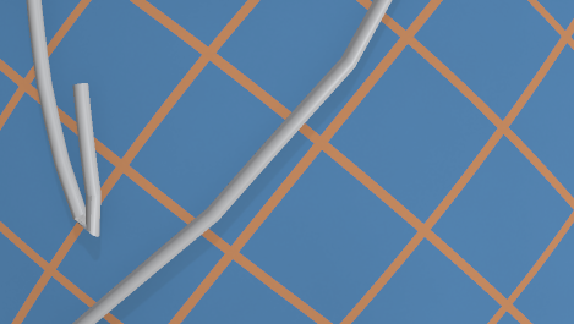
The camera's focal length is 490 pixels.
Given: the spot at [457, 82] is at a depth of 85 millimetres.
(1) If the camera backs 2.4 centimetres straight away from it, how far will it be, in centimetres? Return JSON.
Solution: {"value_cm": 10.9}
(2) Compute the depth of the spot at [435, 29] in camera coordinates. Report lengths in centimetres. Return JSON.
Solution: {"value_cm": 8.4}
